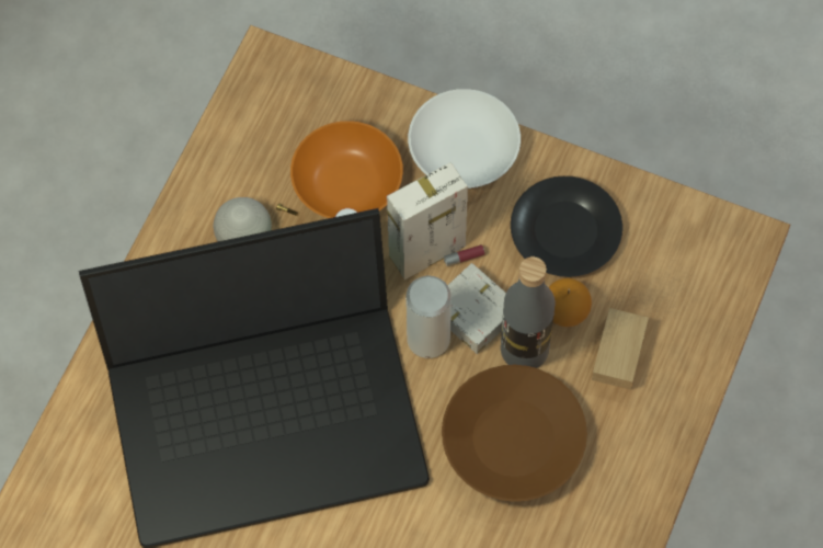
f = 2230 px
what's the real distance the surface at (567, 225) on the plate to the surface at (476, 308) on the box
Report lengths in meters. 0.17
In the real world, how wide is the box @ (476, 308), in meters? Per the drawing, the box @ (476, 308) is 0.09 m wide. 0.09
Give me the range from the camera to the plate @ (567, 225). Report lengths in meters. 2.88
